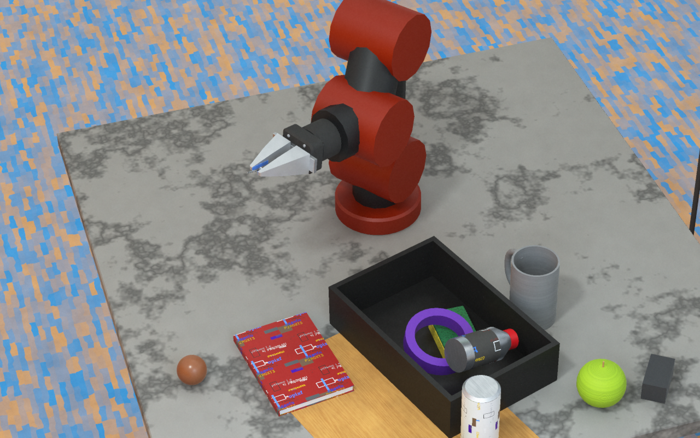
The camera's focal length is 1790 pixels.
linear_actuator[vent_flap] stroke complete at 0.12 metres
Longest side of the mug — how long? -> 0.11 metres
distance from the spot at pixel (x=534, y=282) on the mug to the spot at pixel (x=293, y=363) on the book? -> 0.38 metres
